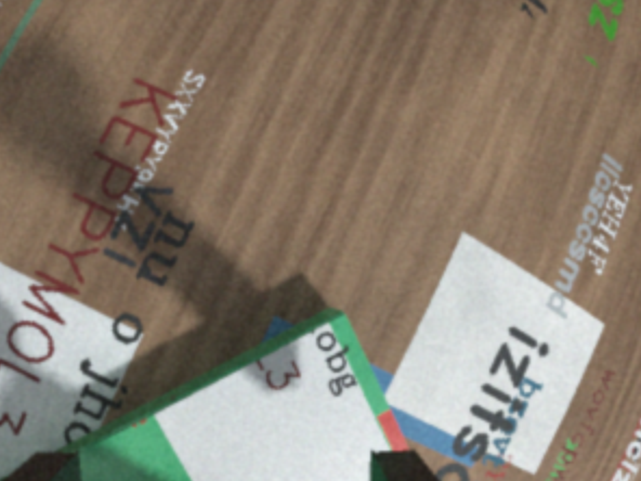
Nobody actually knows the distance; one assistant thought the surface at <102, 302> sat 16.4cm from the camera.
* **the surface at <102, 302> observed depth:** 16.7cm.
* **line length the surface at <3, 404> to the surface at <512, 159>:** 18.9cm.
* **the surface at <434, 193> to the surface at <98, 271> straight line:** 11cm.
